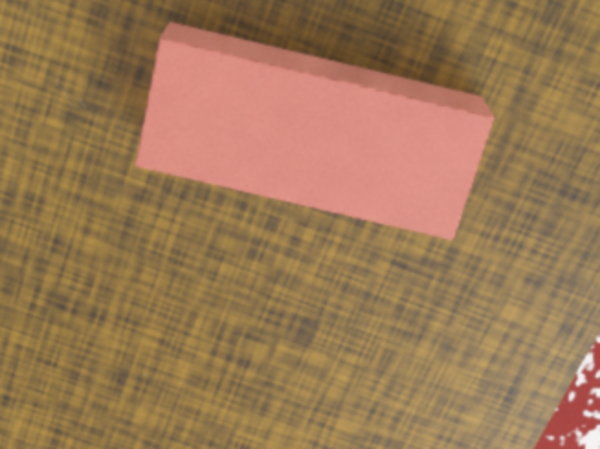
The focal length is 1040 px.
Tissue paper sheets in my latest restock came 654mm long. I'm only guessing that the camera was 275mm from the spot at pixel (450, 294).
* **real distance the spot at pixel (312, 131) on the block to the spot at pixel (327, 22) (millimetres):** 33
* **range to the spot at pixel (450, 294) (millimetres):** 320
